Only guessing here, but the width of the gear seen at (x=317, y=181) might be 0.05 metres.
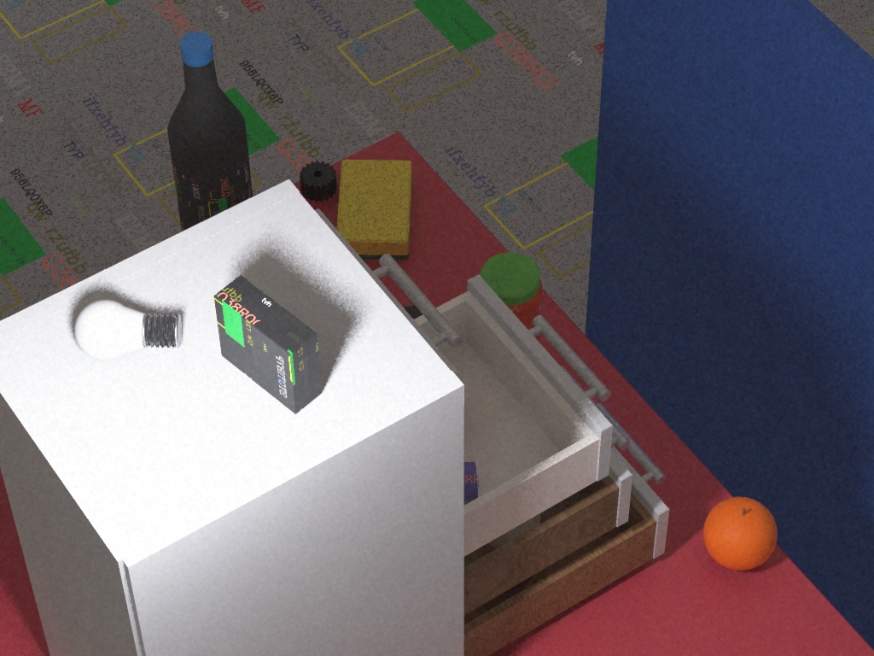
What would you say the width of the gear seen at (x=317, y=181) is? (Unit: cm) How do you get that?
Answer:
Distance from the camera ≈ 248.1 cm
Edge pixels: (301, 182), (336, 180)
Apparent span = sqrt((336 - 301)^2 + (182 - 180)^2) = 35 px
Focal length ≈ 2370 px
Actual span = distance from the camera * apparent span / focal length = 248.1 * 35 / 2370 = 3.7 cm
